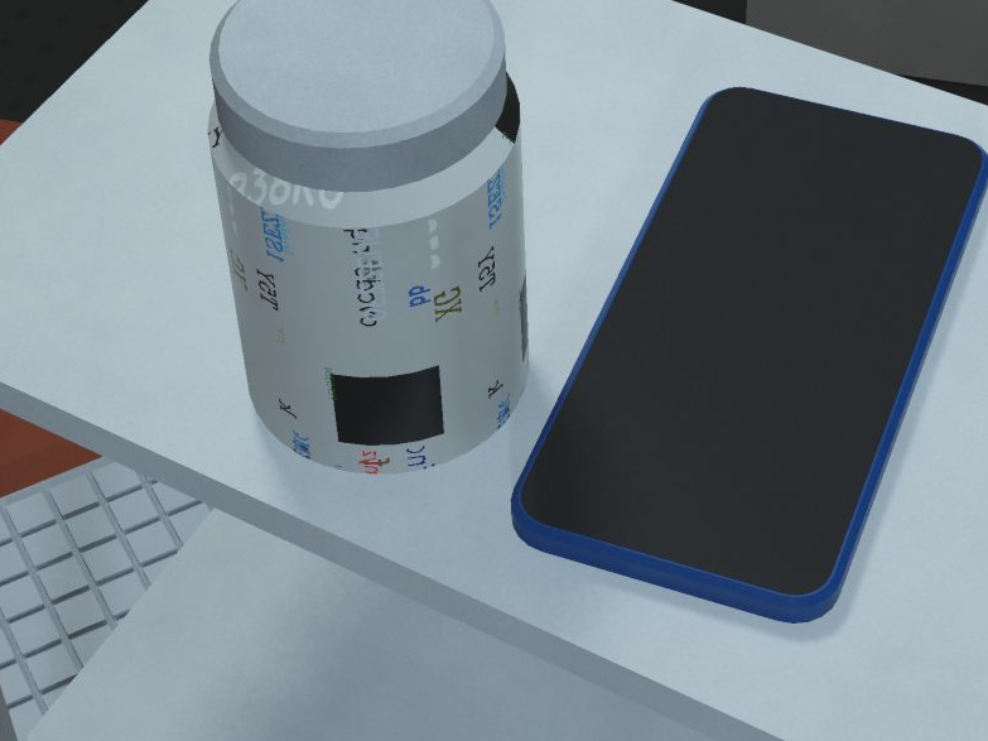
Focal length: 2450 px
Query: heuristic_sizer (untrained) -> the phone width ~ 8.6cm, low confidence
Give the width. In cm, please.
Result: 6.9cm
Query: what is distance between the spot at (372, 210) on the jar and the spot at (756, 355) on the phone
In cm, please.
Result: 10.7cm
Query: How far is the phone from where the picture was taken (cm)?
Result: 52cm
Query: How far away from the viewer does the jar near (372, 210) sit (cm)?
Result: 45.4cm
